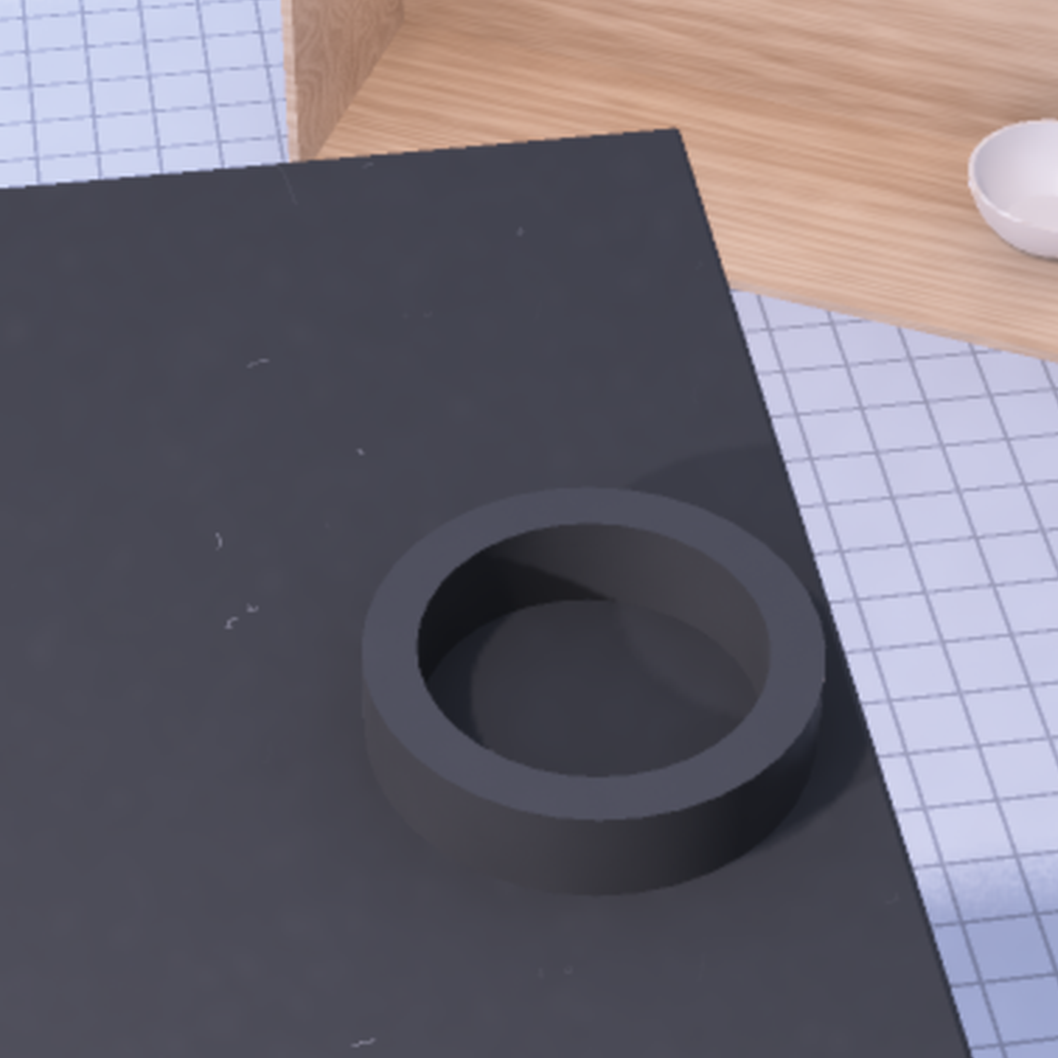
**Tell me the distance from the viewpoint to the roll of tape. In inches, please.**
About 26.2 inches.

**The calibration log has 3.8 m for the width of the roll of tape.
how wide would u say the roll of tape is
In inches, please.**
It looks closer to 3.8 inches, so I'd double-check that 3.8 m.

